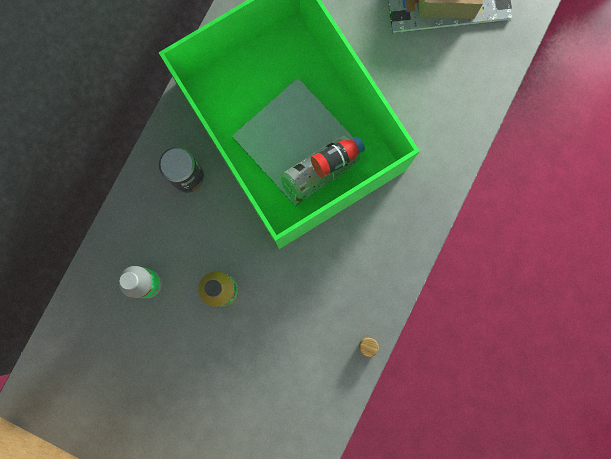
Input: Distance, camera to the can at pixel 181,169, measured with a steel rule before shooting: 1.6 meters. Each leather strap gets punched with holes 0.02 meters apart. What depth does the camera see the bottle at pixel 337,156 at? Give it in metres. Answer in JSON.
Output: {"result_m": 1.58}
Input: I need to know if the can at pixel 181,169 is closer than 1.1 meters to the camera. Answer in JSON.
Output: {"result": false}
